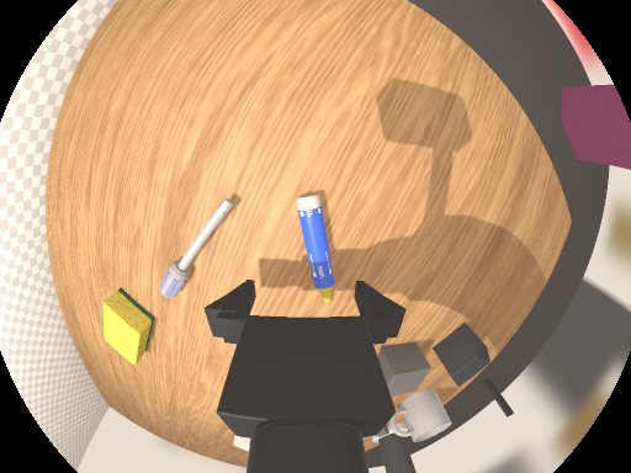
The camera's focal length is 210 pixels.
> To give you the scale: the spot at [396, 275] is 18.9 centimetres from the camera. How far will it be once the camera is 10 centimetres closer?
8.9 centimetres
